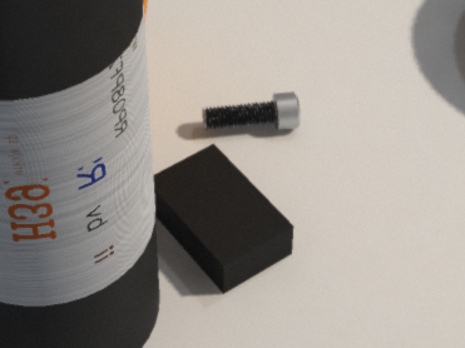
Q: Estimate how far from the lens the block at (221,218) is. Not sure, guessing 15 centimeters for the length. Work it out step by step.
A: True size ~ 4.4 cm
Opposite edges: (174, 164), (266, 268)
Size in the image = sqrt((266 - 174)**2 + (268 - 164)**2) = 139 px
Focal length ~ 1280 px
Depth = focal length * true size / size in the image = 1280 * 4.4 / 139 = 40.5 cm
